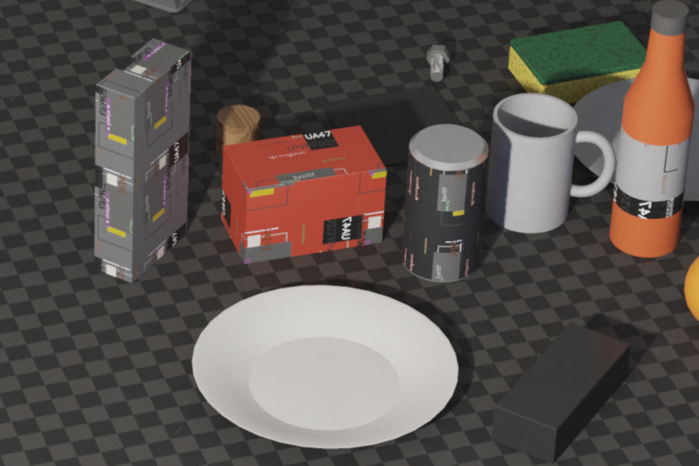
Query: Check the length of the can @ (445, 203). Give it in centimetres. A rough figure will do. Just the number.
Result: 13
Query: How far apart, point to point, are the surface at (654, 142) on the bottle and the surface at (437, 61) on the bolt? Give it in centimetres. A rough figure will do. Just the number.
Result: 34
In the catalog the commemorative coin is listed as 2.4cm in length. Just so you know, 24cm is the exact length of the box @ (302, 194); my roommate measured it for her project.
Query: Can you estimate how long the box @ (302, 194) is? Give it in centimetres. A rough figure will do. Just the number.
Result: 24
